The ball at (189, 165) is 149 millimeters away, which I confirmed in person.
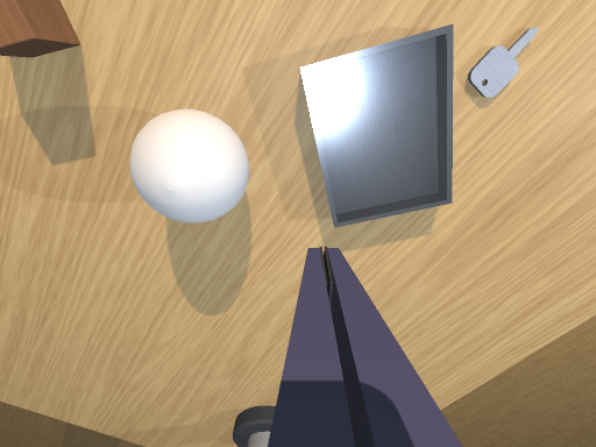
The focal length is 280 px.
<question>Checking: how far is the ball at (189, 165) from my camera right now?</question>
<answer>149 millimeters</answer>
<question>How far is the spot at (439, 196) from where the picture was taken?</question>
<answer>218 millimeters</answer>
